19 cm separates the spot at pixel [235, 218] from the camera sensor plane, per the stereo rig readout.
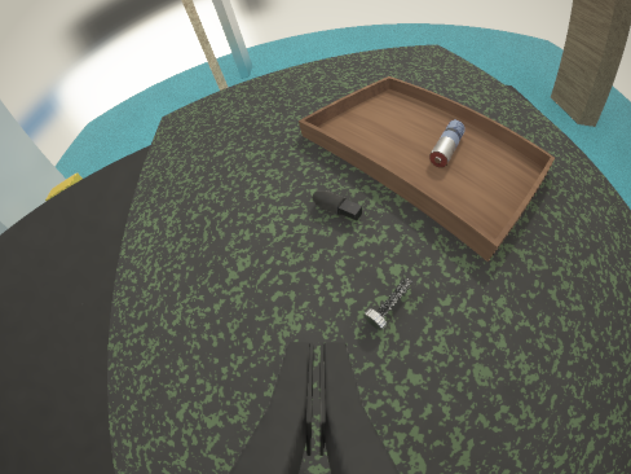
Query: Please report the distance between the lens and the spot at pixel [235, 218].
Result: 19 cm
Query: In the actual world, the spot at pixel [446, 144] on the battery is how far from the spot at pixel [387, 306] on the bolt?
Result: Around 12.3 cm
